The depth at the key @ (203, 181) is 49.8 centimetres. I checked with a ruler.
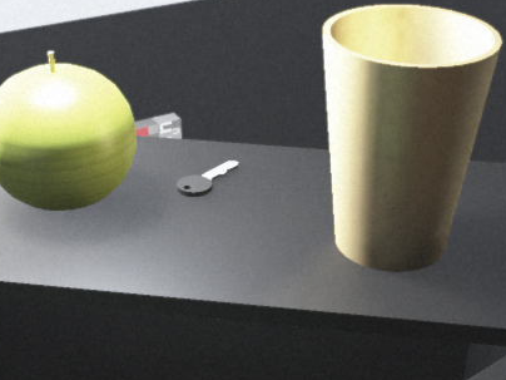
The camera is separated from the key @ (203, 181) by 49.8 centimetres.
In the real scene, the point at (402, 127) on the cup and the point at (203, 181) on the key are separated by 14.6 centimetres, point to point.
